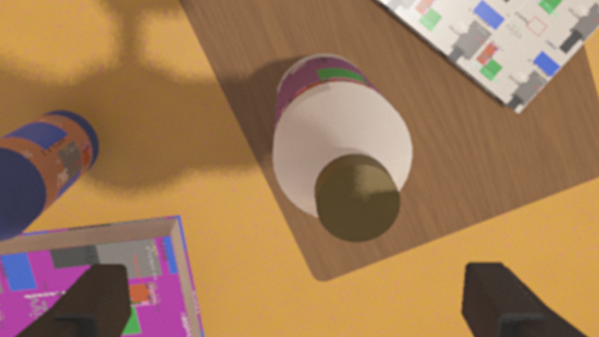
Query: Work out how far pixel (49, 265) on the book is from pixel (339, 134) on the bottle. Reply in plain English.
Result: It's about 25 centimetres.
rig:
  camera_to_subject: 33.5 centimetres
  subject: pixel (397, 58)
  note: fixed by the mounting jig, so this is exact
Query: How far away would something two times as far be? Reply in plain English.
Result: Going by the figure you gave, it's 67 centimetres.
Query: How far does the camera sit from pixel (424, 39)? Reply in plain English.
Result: 33.1 centimetres.
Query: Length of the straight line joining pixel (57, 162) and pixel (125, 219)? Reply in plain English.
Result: I get 9 centimetres.
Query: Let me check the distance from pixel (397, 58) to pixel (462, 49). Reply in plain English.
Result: 3.9 centimetres
